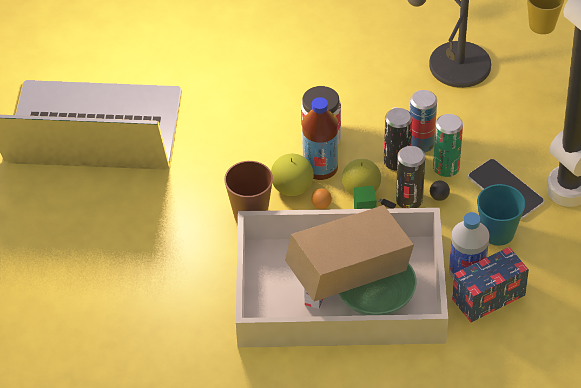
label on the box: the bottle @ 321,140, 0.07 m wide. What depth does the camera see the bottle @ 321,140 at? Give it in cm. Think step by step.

Actual span ~ 7.0 cm (given)
Edges: (302, 138), (337, 138)
Span in pixels = 337 - 302 = 35 px
Focal length ~ 1740 px
Distance from the camera = focal length * actual span / span in pixels = 1740 * 7.0 / 35 = 348.0 cm
